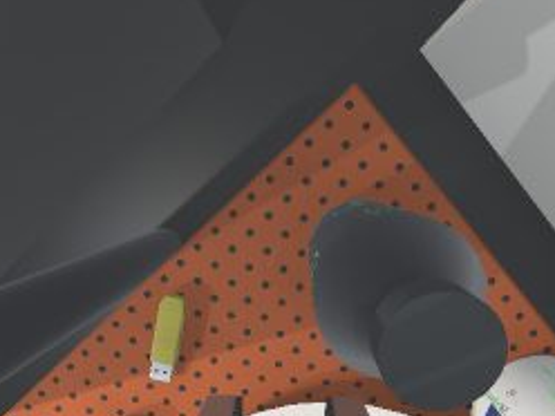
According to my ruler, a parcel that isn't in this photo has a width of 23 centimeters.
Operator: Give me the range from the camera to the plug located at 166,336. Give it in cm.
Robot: 24.3
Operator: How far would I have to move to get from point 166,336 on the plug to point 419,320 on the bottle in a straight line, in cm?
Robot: 18.1
